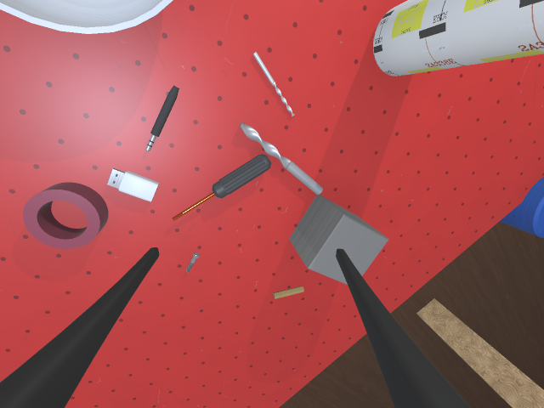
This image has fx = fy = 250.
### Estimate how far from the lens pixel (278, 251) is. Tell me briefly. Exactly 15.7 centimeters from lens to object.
From what you told me, 15.7 centimeters.

